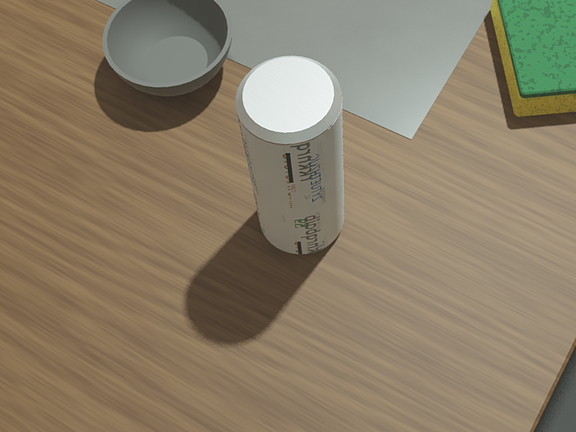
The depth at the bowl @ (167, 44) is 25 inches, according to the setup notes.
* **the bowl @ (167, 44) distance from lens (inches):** 25
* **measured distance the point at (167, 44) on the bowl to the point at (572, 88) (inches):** 11.3
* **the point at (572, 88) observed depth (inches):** 22.3
